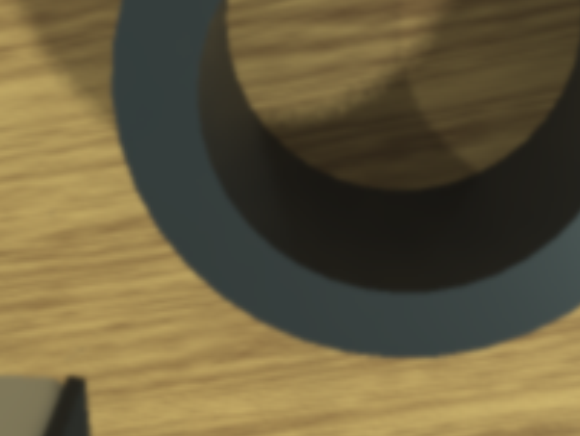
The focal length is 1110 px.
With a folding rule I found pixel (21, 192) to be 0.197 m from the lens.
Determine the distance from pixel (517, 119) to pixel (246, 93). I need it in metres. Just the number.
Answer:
0.045
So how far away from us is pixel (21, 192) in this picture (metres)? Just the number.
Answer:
0.197
